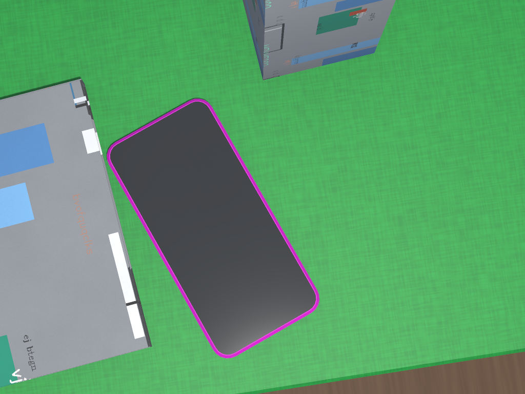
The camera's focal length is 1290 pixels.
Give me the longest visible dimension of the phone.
Approx. 5.6 inches

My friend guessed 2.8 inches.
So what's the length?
Approx. 5.6 inches

